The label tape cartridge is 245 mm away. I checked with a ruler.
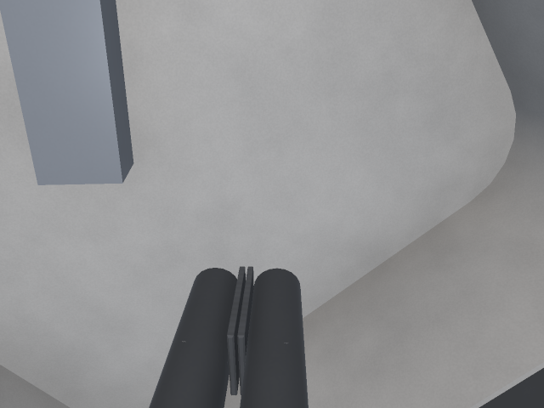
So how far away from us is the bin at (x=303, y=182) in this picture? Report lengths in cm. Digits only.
18.2
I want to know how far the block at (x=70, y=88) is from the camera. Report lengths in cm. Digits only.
13
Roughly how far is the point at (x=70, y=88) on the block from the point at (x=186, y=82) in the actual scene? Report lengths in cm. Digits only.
4.3
